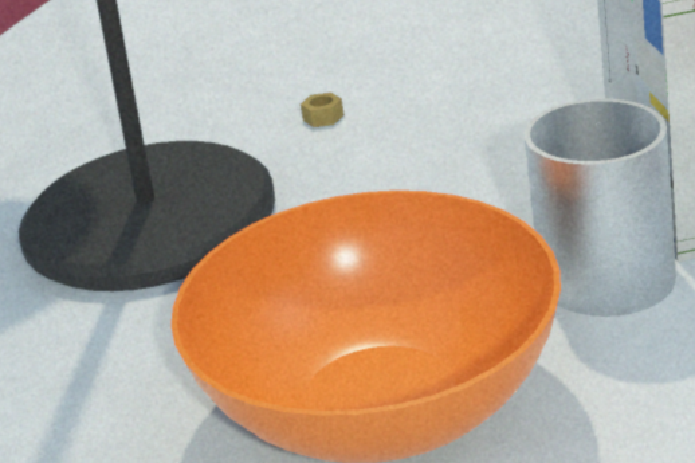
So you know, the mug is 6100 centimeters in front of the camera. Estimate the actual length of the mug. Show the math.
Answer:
6100 centimeters can't be right, so I'll go by the picture.
Depth ≈ 73.1 cm
Endpoints: (593, 99), (607, 316)
Size in pixels = √((607 - 593)² + (316 - 99)²) = 217 px
Focal length ≈ 1400 px
Physical size = depth · size in pixels / focal length = 73.1 · 217 / 1400 = 11.3 cm
